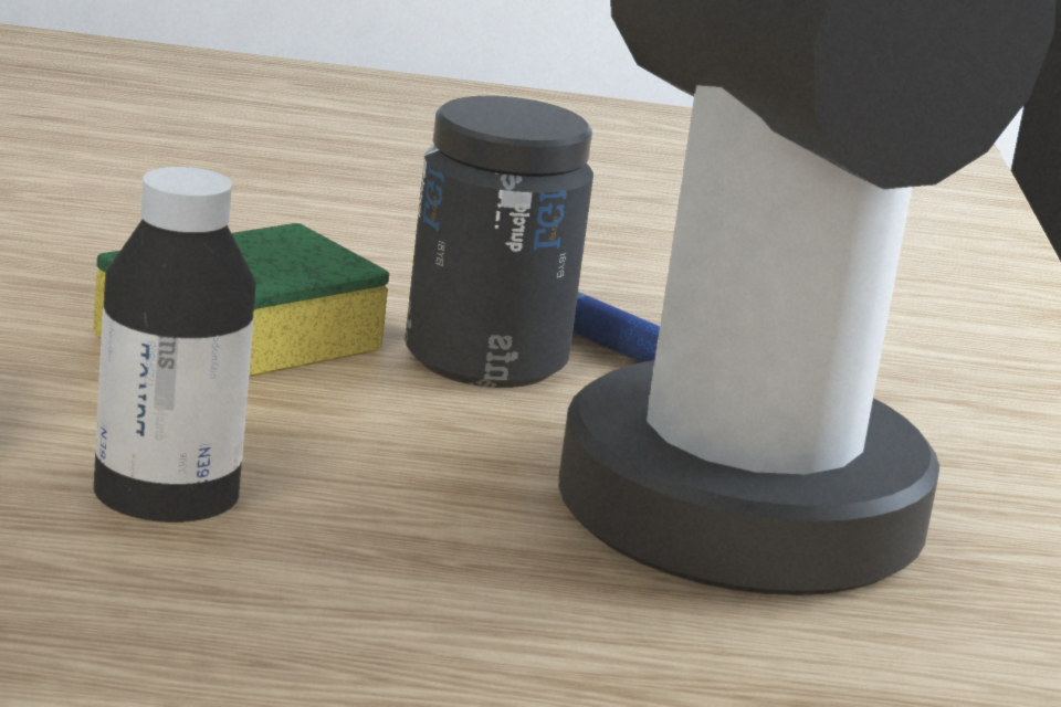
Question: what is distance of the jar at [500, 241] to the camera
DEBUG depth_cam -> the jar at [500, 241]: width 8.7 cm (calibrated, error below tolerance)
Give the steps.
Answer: Actual size = 8.7 cm (as stated)
Endpoints: (417, 231), (582, 252)
Size in the image = √((582 − 417)² + (252 − 231)²) = 166 px
Focal length ≈ 2390 px
Depth = focal length × actual size ÷ size in the image = 2390 × 8.7 ÷ 166 = 125.3 cm
